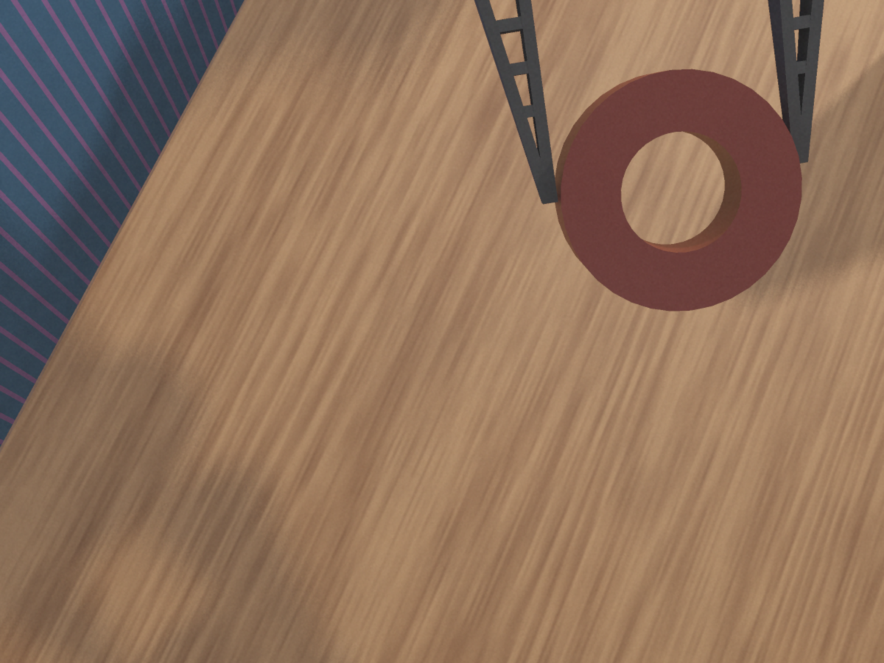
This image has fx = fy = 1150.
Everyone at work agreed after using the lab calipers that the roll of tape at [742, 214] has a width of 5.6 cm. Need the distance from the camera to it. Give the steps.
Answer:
Actual size: about 5.6 cm (as stated)
Endpoints: (557, 190), (801, 190)
Apparent size = 801 - 557 = 244 px
Distance from the camera = focal length * actual size / apparent size = 1150 * 5.6 / 244 = 26.4 cm
